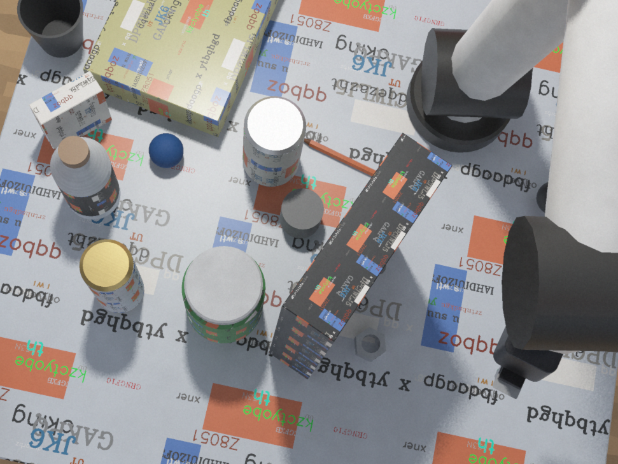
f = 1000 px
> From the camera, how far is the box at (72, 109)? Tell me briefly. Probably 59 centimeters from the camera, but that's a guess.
107.9 centimeters, roughly.
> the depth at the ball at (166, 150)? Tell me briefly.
Approximately 112.3 centimeters.
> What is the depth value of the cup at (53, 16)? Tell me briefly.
It's about 118.2 centimeters away.
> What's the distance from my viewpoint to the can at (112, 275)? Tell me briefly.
98.8 centimeters or so.
